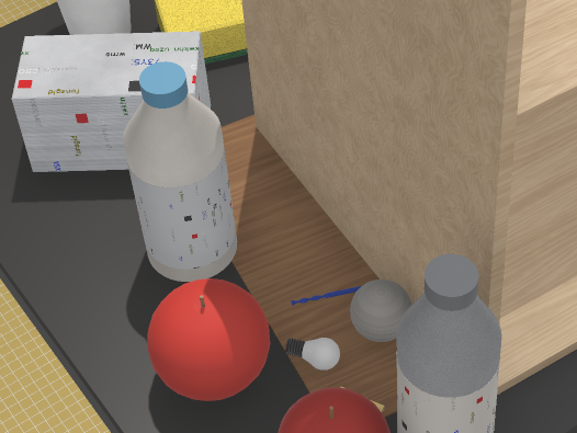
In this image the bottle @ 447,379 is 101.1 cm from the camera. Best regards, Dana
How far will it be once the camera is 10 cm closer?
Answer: That would be 91.1 cm.
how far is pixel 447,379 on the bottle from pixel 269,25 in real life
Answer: A string stretched from pixel 447,379 on the bottle to pixel 269,25 would measure 38.9 cm.
